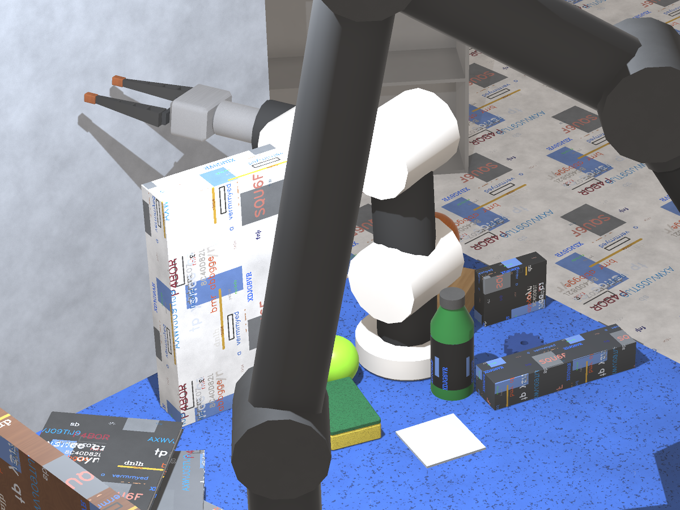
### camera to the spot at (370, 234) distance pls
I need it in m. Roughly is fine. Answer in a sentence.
I'd say 4.3 m.

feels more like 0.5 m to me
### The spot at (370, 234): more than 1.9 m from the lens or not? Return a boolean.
True

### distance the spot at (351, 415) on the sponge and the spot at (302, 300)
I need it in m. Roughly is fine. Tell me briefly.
0.4 m

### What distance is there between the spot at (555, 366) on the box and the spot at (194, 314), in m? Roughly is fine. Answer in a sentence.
My estimate is 0.4 m.

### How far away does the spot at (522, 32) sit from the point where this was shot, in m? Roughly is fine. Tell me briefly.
About 1.8 m.

